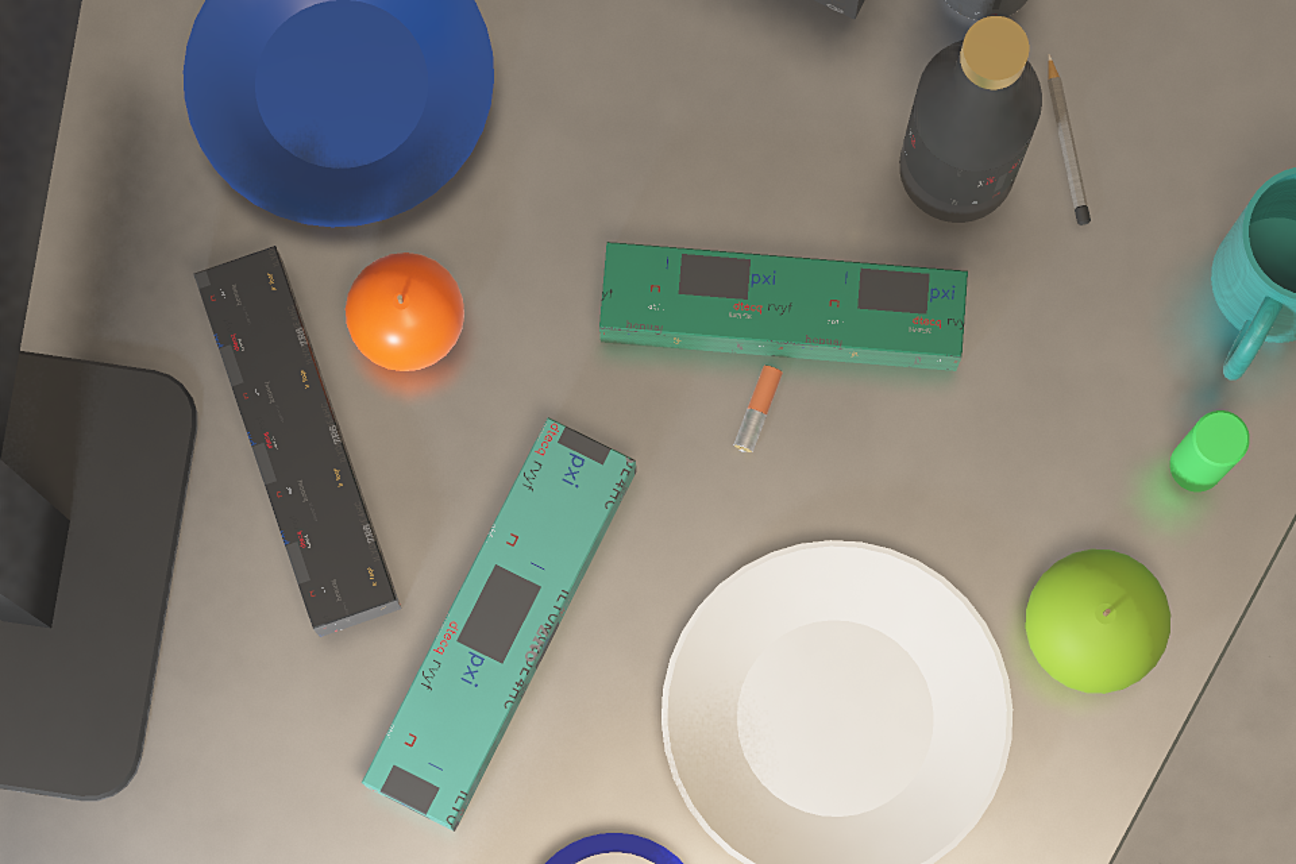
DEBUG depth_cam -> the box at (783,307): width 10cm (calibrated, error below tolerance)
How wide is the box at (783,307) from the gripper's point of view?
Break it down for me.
True span = 10.0 cm (given)
Answer: 10.0 cm
